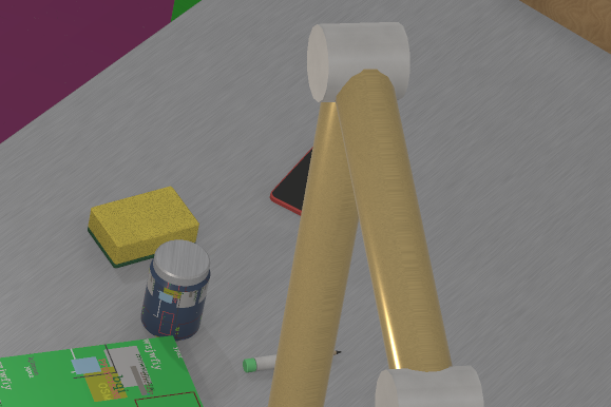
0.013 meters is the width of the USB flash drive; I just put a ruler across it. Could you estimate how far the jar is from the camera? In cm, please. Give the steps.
Real size ~ 6.8 cm
Edge pixels: (147, 284), (205, 295)
Size in the image = sqrt((205 - 147)**2 + (295 - 284)**2) = 59 px
Focal length ~ 3450 px
Depth = focal length * real size / size in the image = 3450 * 6.8 / 59 = 397.6 cm
